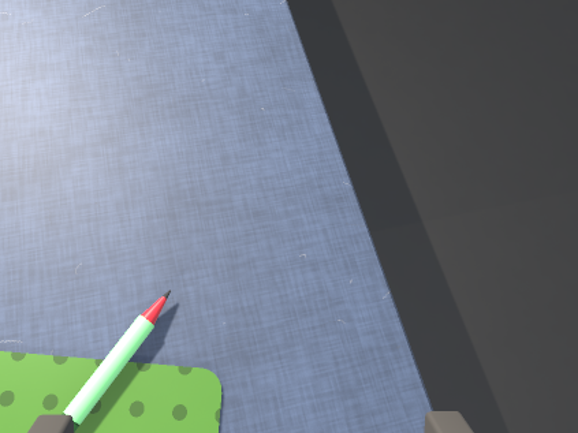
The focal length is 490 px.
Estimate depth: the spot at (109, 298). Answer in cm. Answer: 26.7 cm.
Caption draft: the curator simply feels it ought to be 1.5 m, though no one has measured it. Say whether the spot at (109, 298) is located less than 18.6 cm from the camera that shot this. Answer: No.
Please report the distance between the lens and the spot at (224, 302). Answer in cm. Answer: 27.7 cm.
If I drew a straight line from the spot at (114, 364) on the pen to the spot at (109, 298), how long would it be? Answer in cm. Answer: 3.9 cm.
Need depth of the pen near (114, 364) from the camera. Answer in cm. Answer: 24.3 cm.
